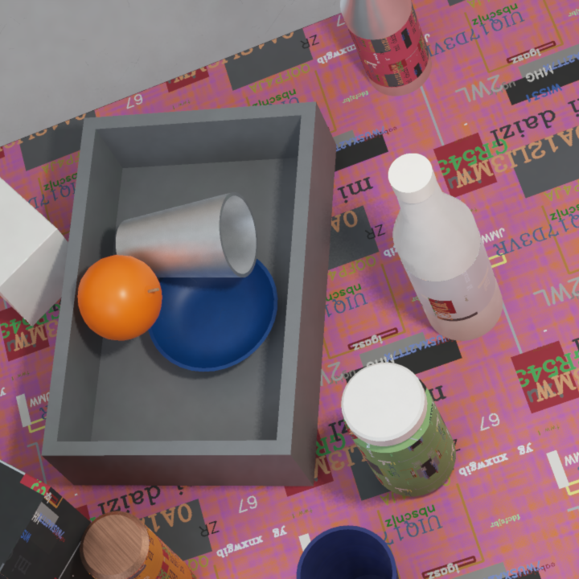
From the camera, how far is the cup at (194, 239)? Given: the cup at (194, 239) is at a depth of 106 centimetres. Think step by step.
Depth = 106.0 cm (your figure)
Answer: 106.0 cm
